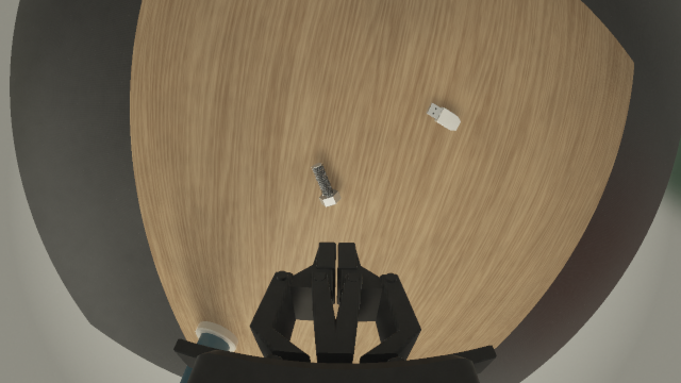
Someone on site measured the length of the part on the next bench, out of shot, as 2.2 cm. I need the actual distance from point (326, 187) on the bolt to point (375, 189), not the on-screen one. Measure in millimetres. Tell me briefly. The distance from point (326, 187) on the bolt to point (375, 189) is 53 millimetres.
